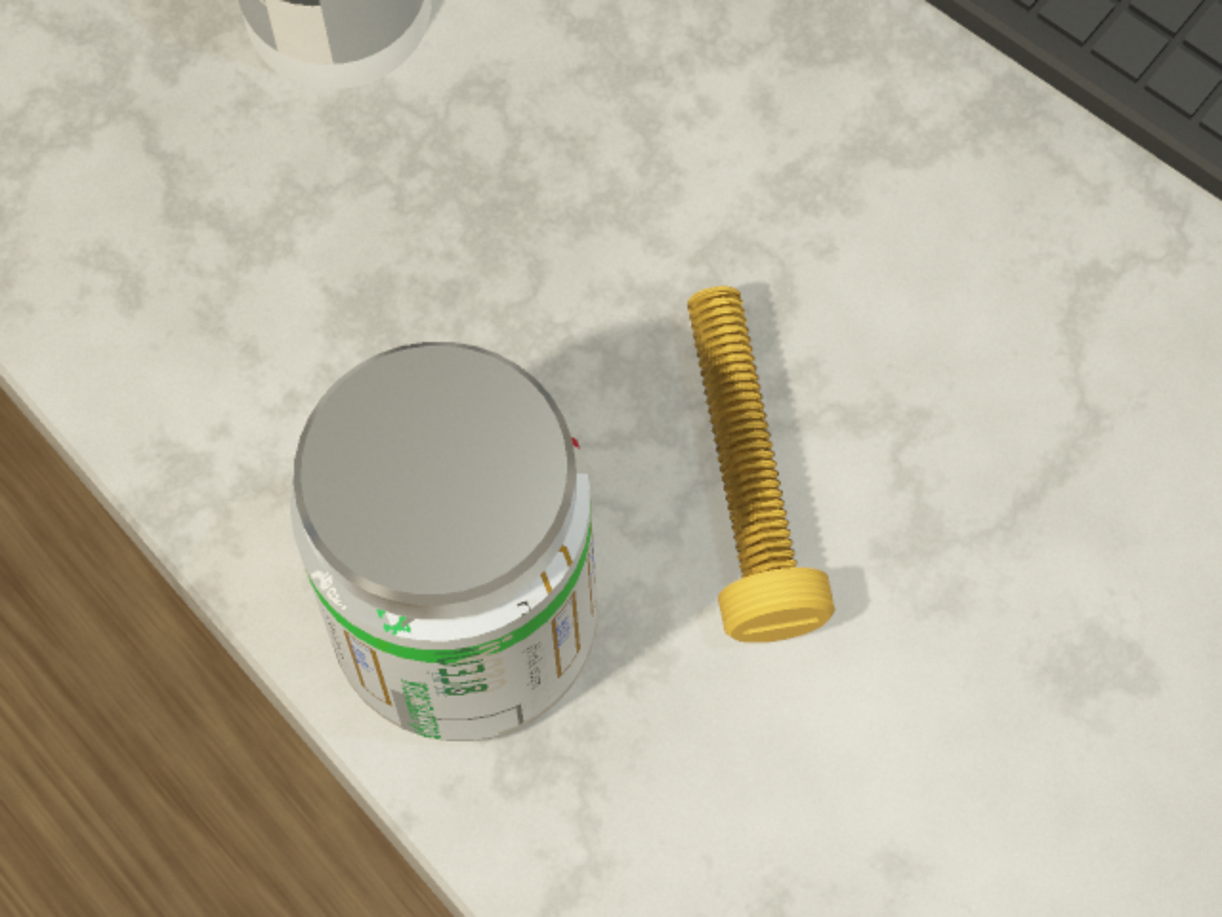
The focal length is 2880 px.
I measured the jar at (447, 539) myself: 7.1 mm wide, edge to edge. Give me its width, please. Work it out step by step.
7.1 mm can't be right, so I'll go by the picture.
Distance from the camera ~ 69.9 cm
Edge pixels: (311, 587), (588, 494)
Size in pixels = sqrt((588 - 311)**2 + (587 - 494)**2) = 292 px
True size = distance from the camera * size in pixels / focal length = 69.9 * 292 / 2880 = 7.1 cm
